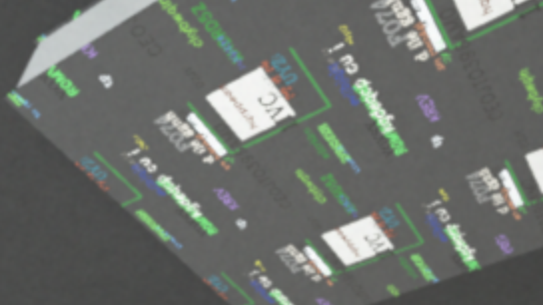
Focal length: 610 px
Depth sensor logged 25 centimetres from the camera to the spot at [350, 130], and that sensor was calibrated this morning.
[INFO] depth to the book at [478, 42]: 22.5 centimetres
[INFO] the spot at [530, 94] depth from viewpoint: 24 centimetres
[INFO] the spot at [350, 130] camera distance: 25 centimetres
